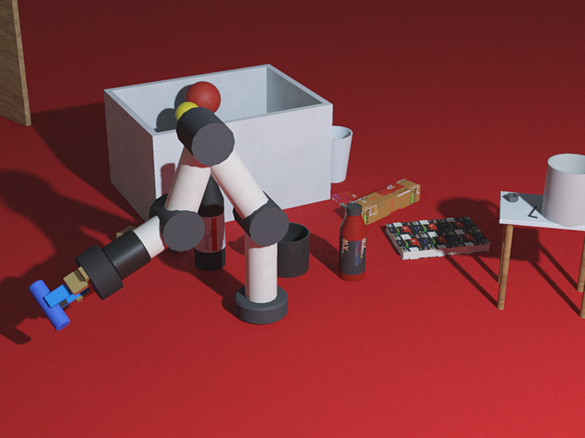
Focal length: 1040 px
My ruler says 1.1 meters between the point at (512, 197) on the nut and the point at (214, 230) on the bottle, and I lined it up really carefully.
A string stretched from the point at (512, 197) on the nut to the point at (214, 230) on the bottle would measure 1.1 meters.
